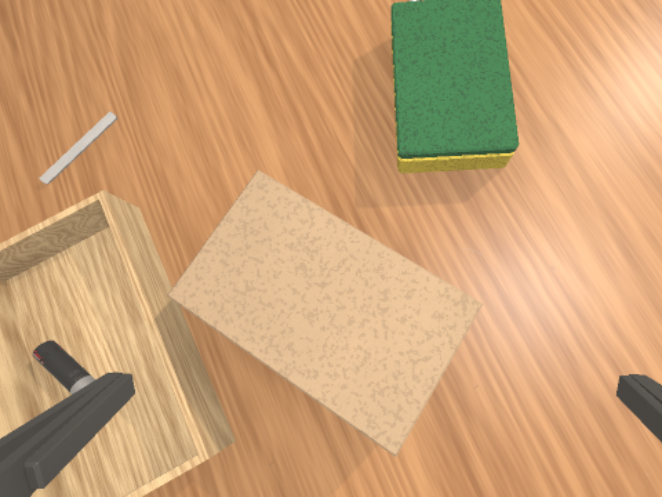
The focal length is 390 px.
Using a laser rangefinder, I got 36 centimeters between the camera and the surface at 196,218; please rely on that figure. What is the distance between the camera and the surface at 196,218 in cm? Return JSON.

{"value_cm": 36}

